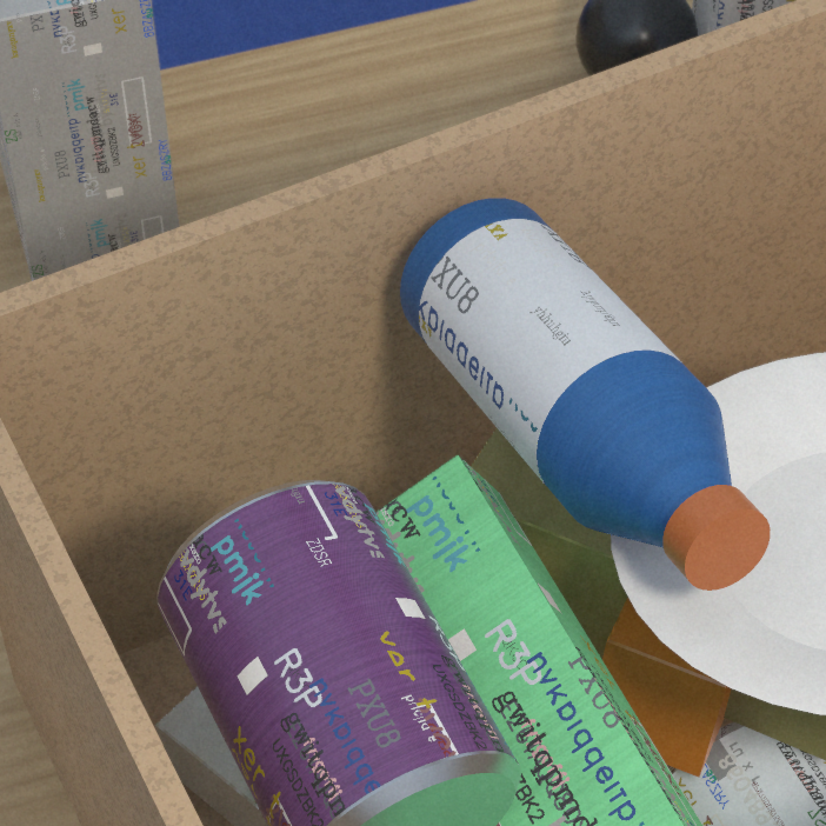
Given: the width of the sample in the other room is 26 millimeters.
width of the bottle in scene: 57 millimeters
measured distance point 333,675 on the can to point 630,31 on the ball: 477 millimeters
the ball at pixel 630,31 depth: 1121 millimeters
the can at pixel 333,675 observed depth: 730 millimeters
